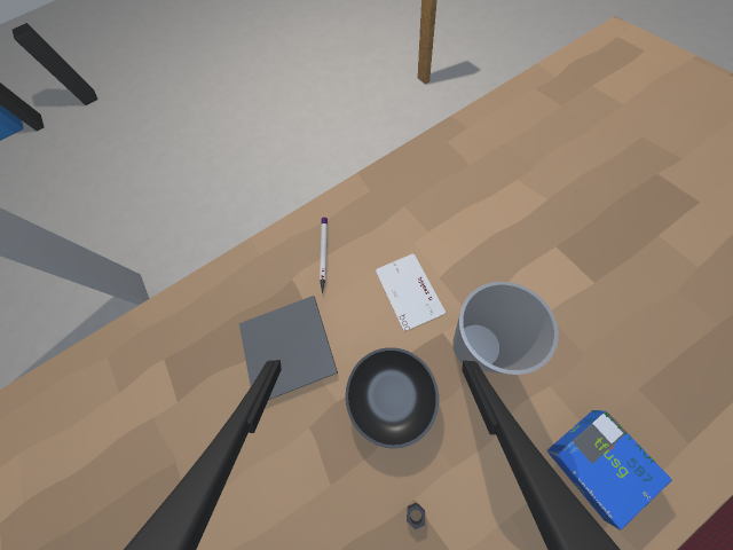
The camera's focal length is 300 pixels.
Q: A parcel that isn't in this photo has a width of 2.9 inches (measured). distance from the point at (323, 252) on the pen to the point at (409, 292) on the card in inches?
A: 4.8 inches
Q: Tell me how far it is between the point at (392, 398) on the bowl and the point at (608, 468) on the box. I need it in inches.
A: 7.7 inches
